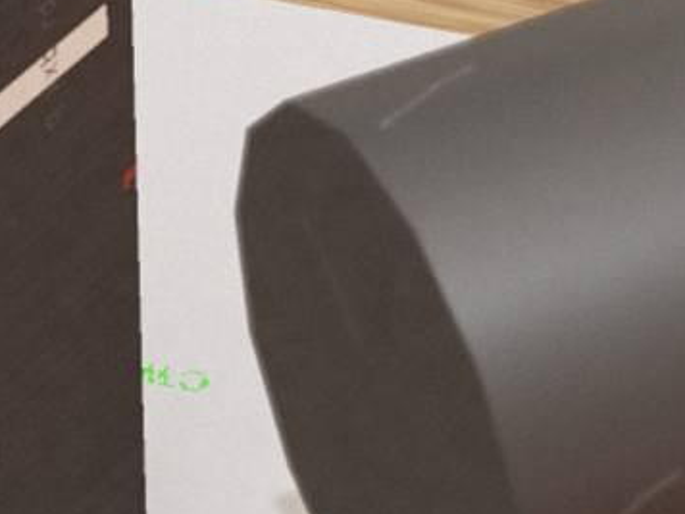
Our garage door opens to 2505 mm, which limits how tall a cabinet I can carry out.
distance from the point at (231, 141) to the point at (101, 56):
213 mm
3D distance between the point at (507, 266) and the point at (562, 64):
27 mm
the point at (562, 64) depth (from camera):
561 mm
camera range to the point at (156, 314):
1065 mm
